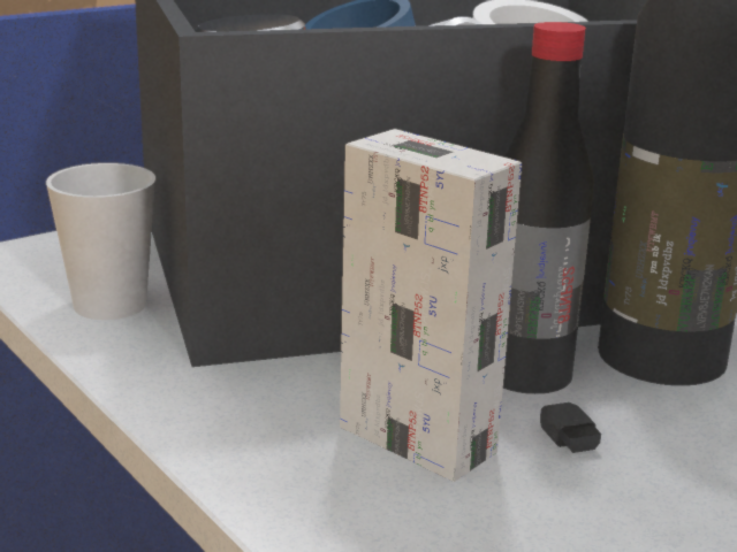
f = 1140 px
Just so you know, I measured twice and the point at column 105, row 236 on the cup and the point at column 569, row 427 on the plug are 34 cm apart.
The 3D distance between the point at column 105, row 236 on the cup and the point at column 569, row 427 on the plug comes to 34 cm.
